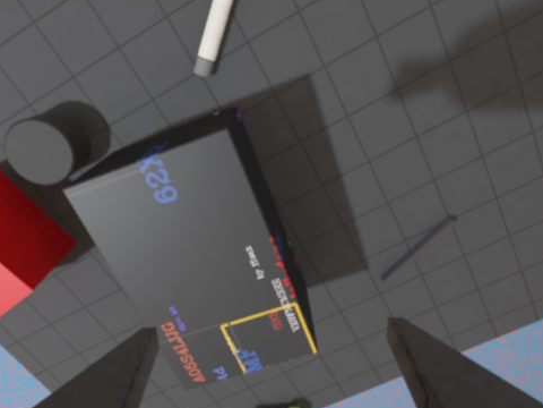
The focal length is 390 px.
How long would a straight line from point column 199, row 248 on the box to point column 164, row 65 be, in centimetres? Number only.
12.3

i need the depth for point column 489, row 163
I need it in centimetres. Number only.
28

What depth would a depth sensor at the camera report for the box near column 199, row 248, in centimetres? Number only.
21.3

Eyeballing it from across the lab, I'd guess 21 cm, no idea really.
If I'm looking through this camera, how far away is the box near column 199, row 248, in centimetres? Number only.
21.3

